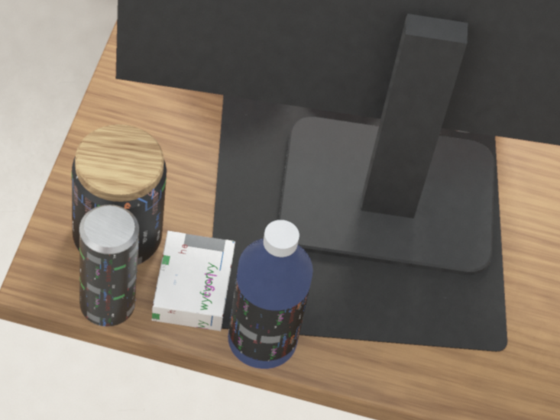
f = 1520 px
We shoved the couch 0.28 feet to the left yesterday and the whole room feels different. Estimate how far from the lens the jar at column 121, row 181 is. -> It's roughly 4.6 feet from the lens.
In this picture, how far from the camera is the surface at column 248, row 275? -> Roughly 4.4 feet from the viewpoint.
